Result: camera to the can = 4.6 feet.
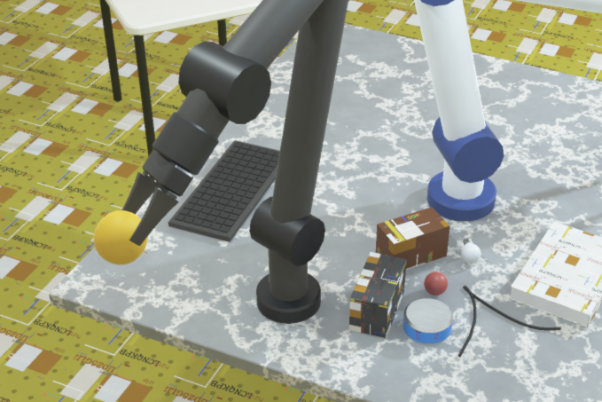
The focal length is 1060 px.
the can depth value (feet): 4.6
